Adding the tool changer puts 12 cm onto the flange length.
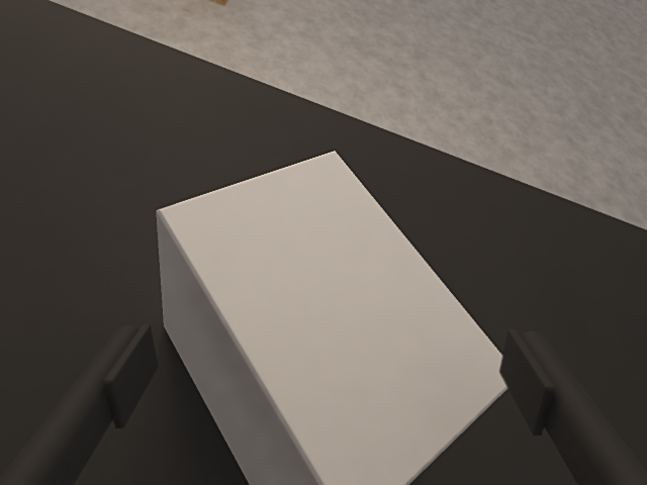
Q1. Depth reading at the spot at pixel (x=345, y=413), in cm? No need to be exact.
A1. 10 cm

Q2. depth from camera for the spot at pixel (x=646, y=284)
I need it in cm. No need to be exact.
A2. 29 cm

